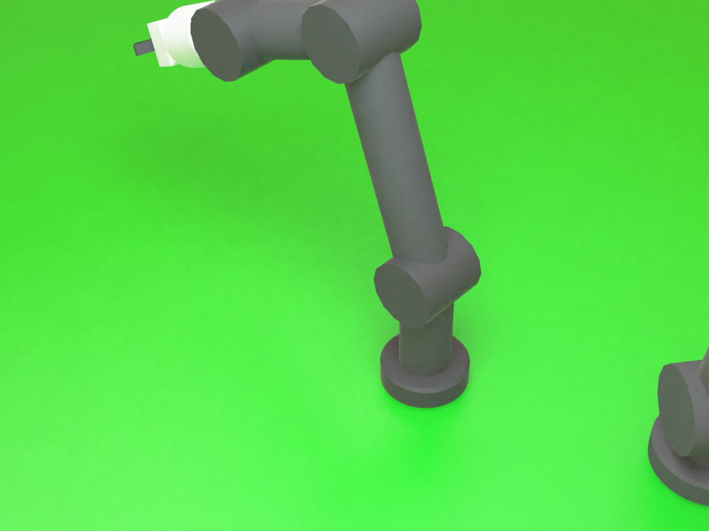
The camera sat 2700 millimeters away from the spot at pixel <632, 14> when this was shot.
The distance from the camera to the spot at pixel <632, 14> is 2700 millimeters.
